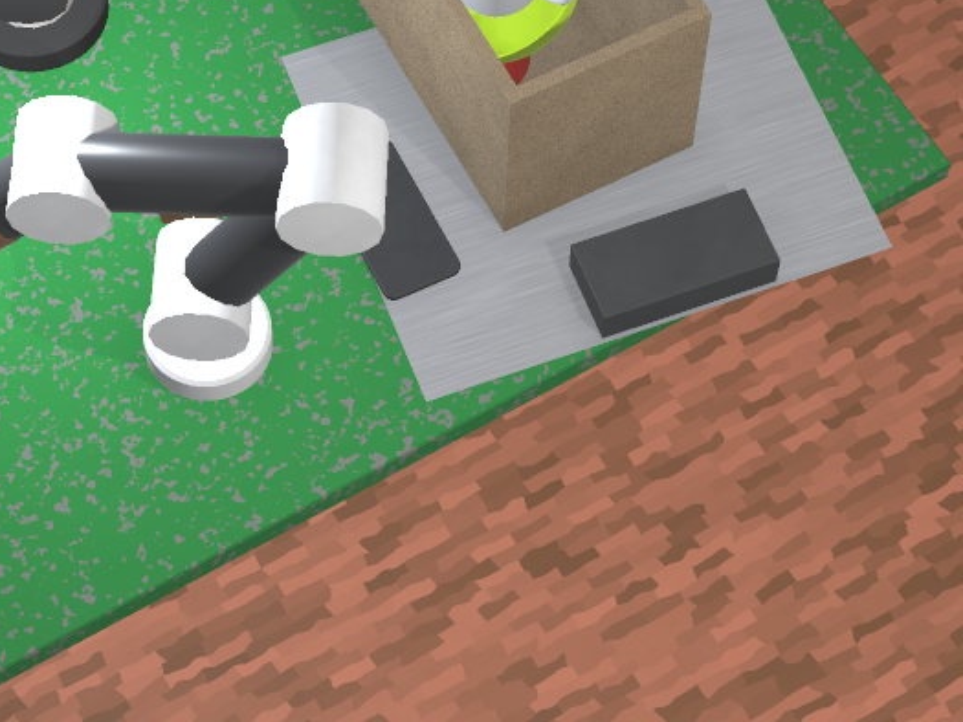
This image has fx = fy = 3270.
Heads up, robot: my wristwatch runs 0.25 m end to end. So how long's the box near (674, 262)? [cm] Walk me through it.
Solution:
Depth ≈ 293.9 cm
Edges: (582, 293), (765, 232)
Size in pixels = √((765 - 582)² + (293 - 232)²) = 193 px
Real size = depth · size in pixels / focal length = 293.9 · 193 / 3270 = 17.3 cm
